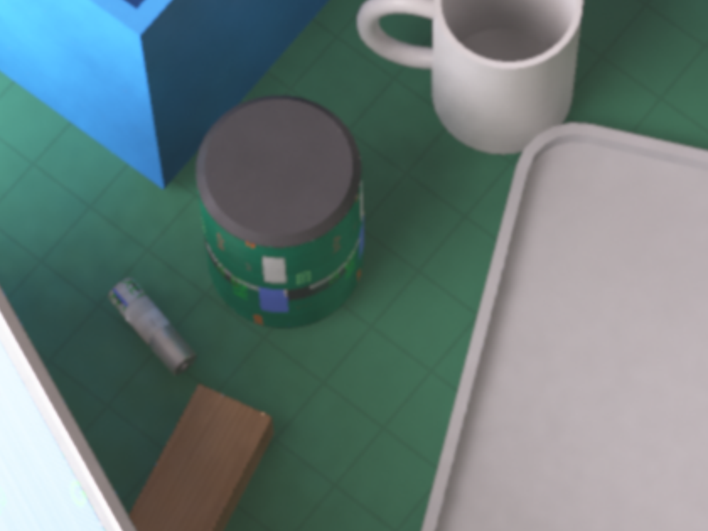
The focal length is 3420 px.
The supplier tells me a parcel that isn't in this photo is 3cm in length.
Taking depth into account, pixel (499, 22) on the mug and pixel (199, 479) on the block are 28cm apart.
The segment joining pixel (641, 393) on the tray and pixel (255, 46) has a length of 25cm.
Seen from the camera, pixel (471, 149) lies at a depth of 164cm.
